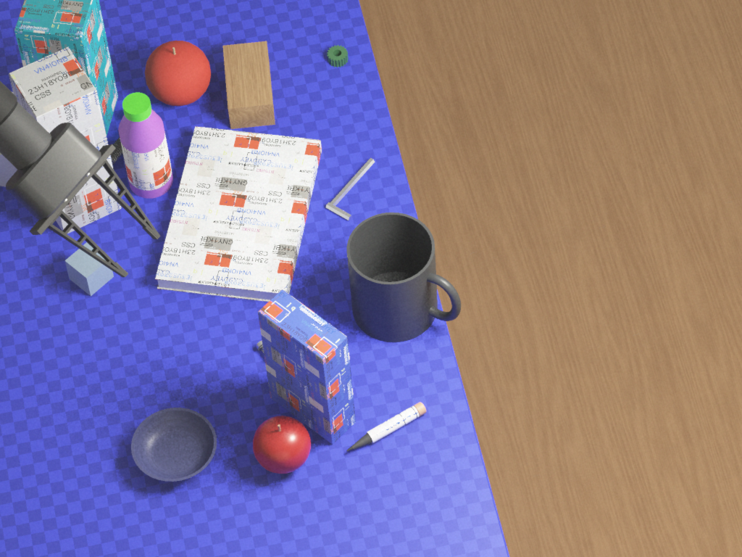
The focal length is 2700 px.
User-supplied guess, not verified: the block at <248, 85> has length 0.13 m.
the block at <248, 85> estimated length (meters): 0.1
